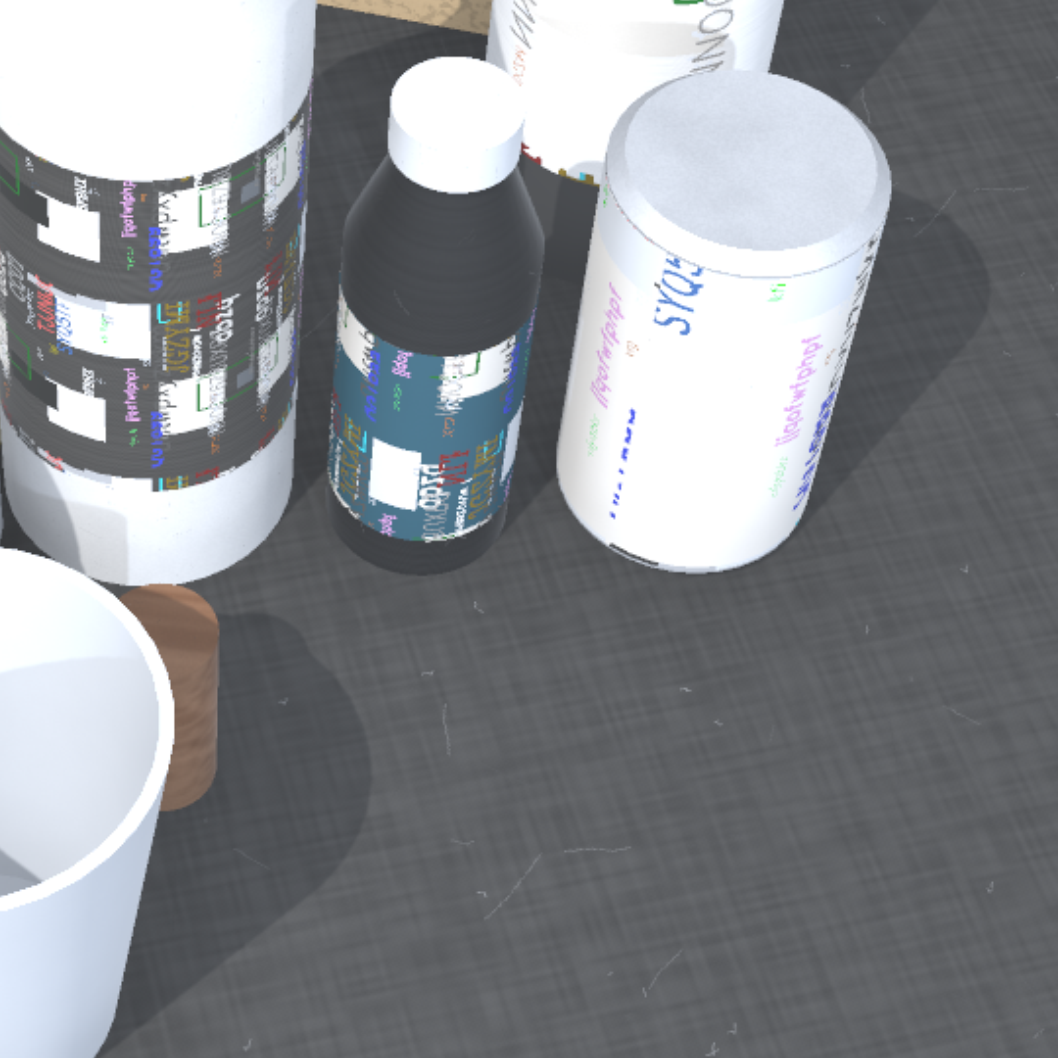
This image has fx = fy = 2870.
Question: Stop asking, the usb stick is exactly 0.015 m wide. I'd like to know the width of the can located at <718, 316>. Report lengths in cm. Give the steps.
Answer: Depth: about 68.3 cm
Opposite edges: (584, 284), (845, 357)
Size in pixels = sqrt((845 - 584)^2 + (357 - 284)^2) = 271 px
Physical size = depth * size in pixels / focal length = 68.3 * 271 / 2870 = 6.4 cm
